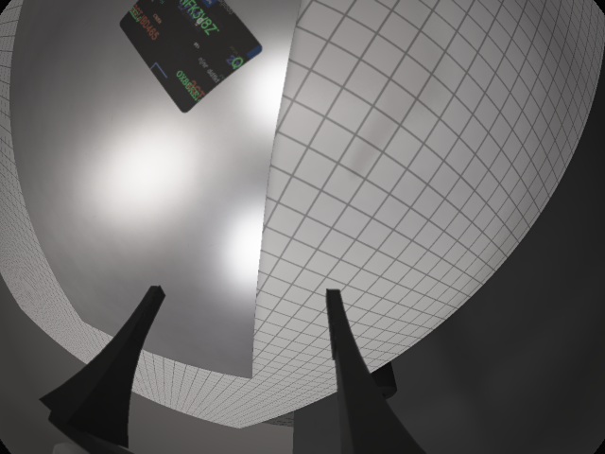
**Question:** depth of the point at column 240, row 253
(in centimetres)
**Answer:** Around 14.8 centimeters

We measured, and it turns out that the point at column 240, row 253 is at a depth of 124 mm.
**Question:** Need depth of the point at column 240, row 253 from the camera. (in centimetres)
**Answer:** 12.4 centimeters

